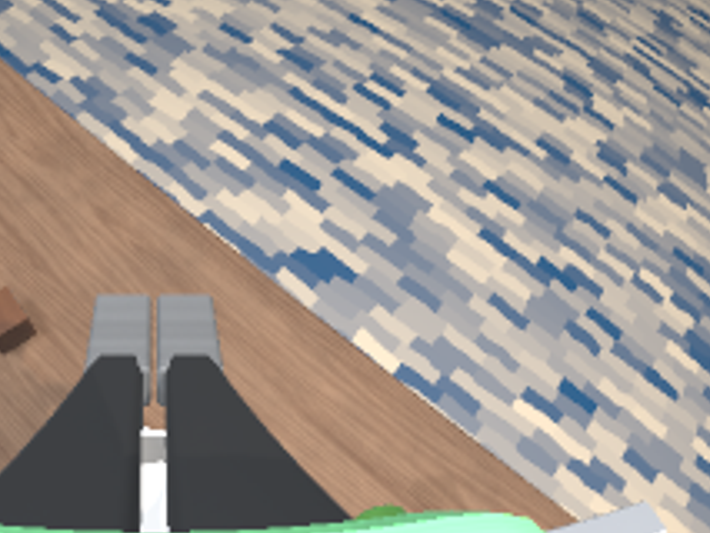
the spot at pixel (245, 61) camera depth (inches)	54.8
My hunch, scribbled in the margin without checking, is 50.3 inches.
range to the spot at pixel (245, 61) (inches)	54.8
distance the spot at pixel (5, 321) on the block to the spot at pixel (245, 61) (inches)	45.5
